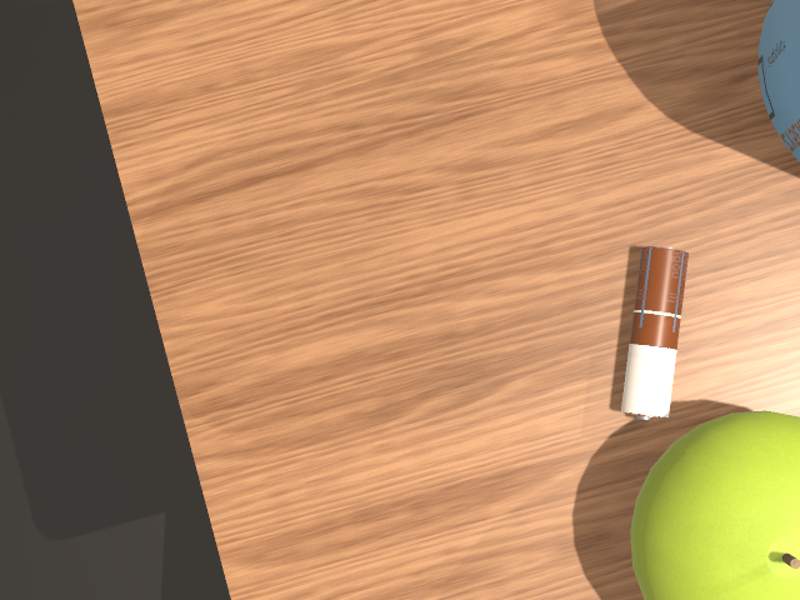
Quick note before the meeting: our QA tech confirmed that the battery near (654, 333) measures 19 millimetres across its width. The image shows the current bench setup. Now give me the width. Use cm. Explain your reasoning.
Physical span = 1.9 cm (from the question)
There's nothing to calculate: the width is 1.9 cm.
